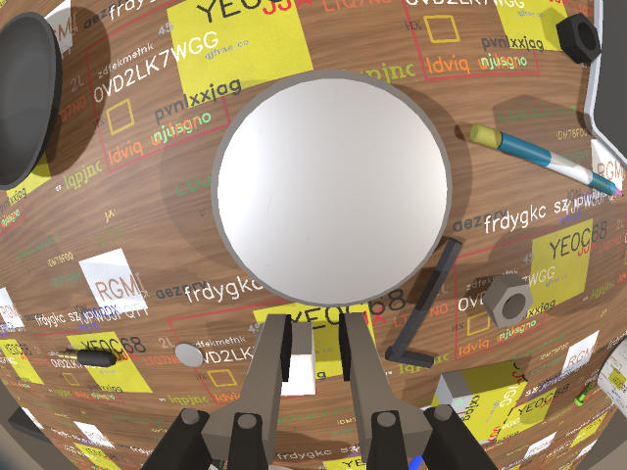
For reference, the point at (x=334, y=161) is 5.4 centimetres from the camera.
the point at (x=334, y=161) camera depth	5.4 centimetres
